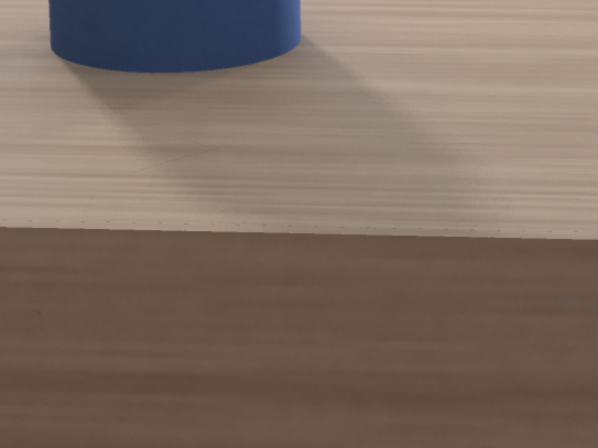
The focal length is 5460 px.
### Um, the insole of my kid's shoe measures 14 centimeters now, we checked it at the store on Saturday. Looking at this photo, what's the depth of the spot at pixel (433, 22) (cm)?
~98.6 centimeters.

